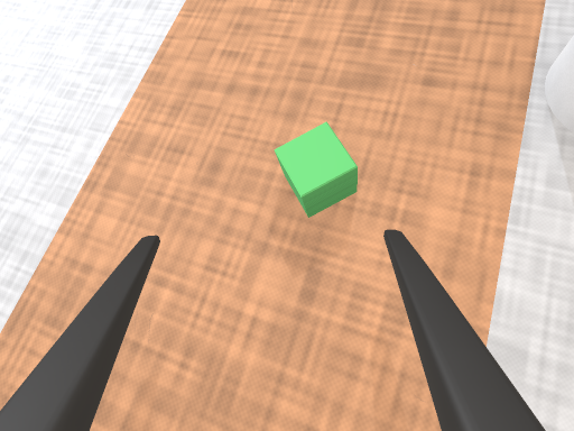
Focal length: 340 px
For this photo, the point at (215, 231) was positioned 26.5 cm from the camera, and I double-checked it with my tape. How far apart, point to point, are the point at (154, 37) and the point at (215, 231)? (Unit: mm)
230 mm

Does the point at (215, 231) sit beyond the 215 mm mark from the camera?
Yes

